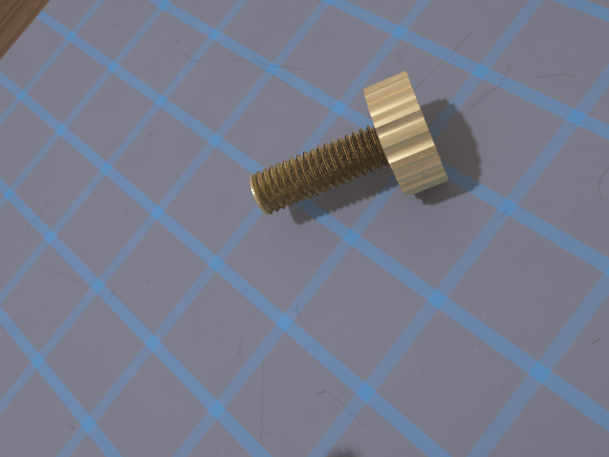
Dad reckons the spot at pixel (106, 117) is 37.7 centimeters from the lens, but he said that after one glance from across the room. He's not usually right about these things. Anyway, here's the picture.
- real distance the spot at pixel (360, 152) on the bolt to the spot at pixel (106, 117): 13.8 centimeters.
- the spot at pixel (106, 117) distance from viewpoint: 29.1 centimeters.
